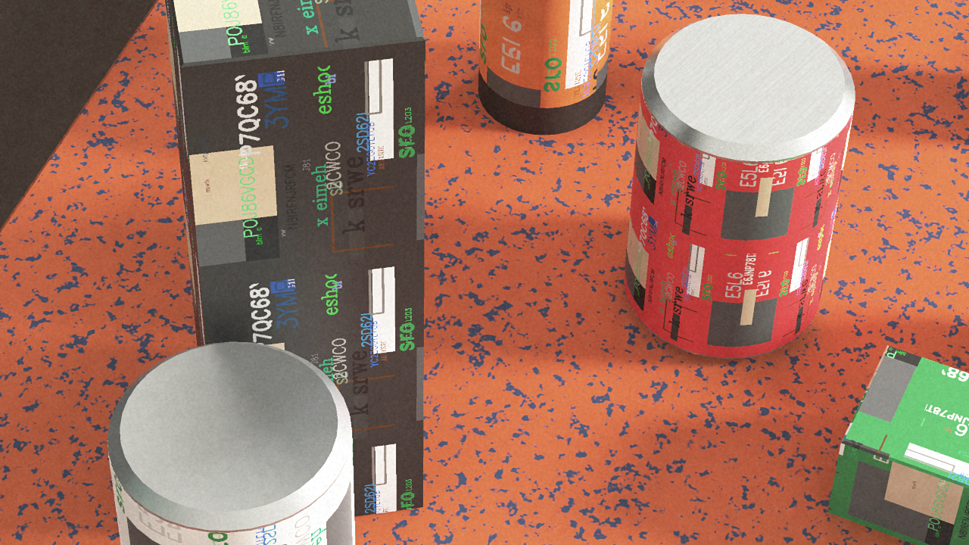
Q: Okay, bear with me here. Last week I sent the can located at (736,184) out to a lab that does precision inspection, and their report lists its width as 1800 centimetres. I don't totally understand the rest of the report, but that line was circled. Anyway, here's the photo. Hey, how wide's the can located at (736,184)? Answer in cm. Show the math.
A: 1800 centimetres can't be right, so I'll go by the picture.
Distance ≈ 91.1 cm
Edge pixels: (633, 177), (838, 195)
Span in pixels = √((838 − 633)² + (195 − 177)²) = 206 px
Focal length ≈ 2580 px
Real span = distance × span in pixels ÷ focal length = 91.1 × 206 ÷ 2580 = 7.3 cm
